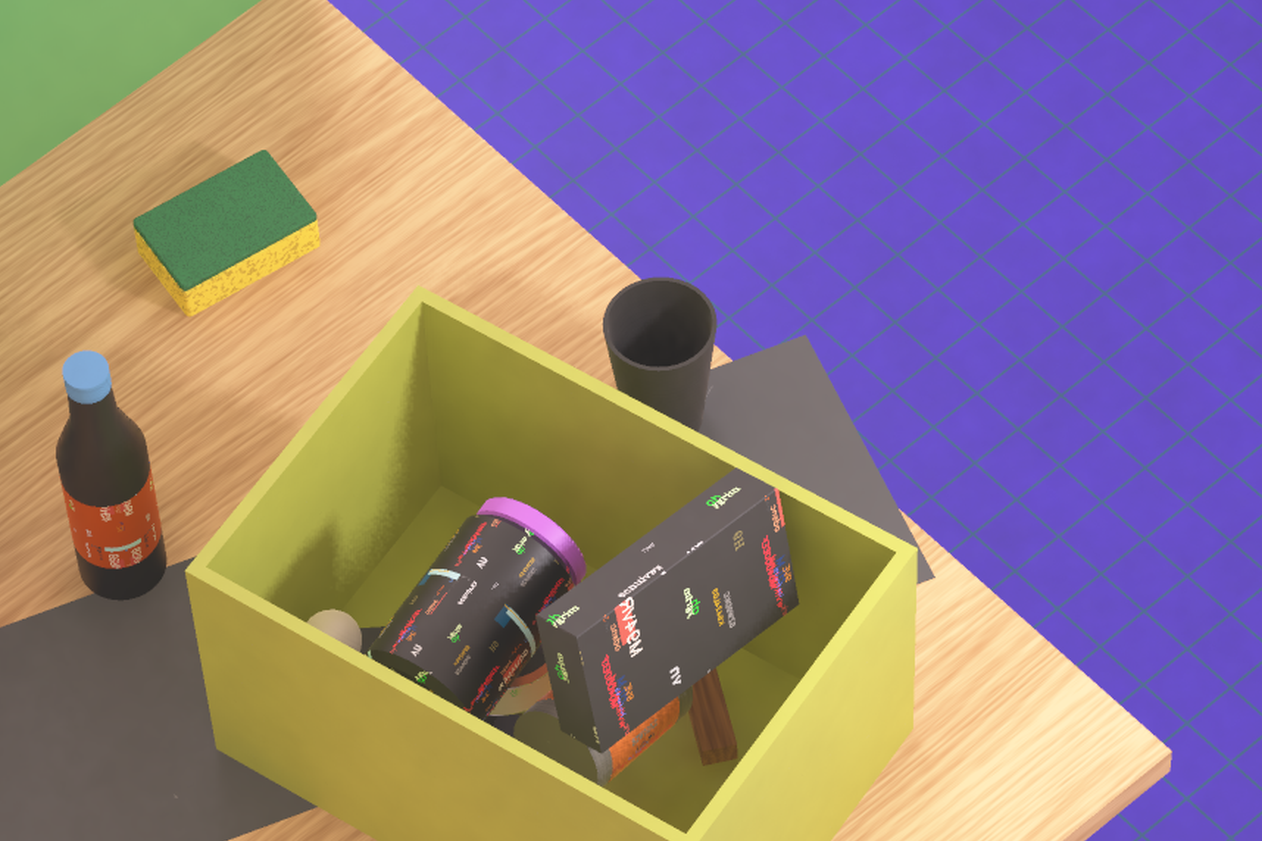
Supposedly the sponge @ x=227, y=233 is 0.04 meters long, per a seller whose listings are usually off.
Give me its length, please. Around 0.12 meters.
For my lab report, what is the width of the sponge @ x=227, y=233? Around 0.08 meters.
